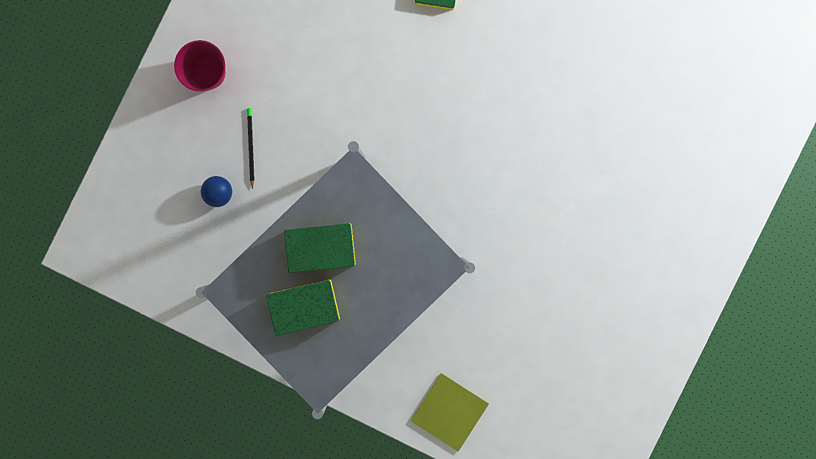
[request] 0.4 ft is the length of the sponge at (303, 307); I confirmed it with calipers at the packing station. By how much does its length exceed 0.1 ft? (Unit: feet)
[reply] 0.3 ft
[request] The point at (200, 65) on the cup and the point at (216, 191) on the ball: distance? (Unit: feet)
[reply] 0.9 ft
